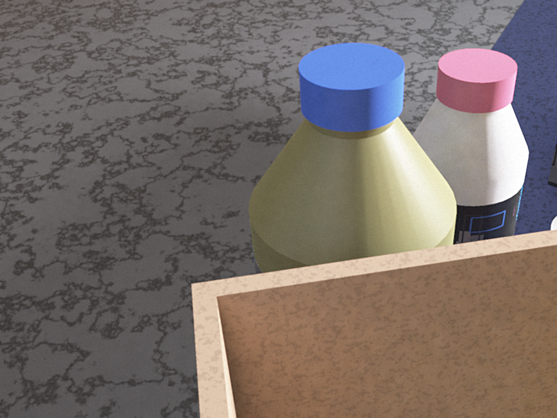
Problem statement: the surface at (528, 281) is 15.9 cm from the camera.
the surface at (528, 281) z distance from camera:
15.9 cm
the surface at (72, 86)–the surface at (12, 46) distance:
34.2 cm
